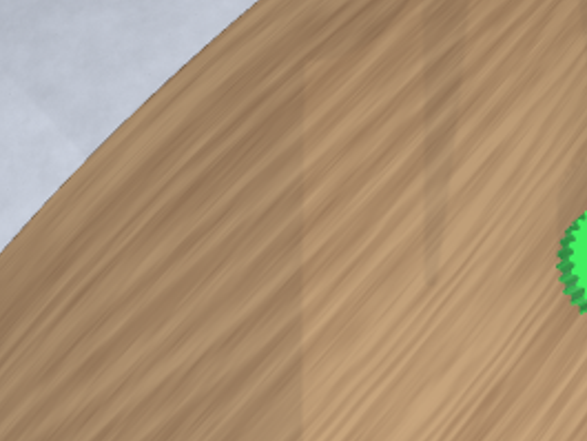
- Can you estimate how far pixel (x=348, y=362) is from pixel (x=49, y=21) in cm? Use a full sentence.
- Measured point to point, pixel (x=49, y=21) and pixel (x=348, y=362) are 105.7 cm apart.
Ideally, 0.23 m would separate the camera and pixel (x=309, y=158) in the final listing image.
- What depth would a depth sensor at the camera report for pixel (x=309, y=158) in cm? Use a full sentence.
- The distance between the lens and pixel (x=309, y=158) is 24 cm.
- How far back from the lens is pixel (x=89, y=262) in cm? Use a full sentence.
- Pixel (x=89, y=262) sits 23.3 cm from the camera.
